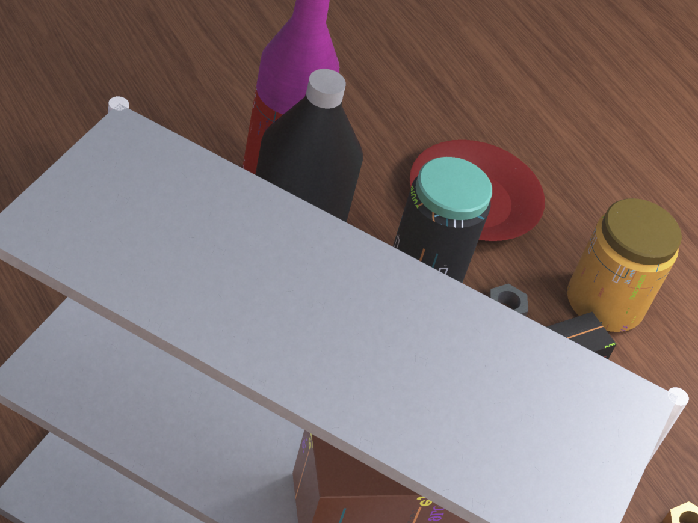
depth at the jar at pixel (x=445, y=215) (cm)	125
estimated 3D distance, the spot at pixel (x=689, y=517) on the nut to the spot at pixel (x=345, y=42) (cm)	70
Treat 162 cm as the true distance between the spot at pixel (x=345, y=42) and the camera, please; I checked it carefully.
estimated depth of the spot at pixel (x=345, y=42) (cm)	162
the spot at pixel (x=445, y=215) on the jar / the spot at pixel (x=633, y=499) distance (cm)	32
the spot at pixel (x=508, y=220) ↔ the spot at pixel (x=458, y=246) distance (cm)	19
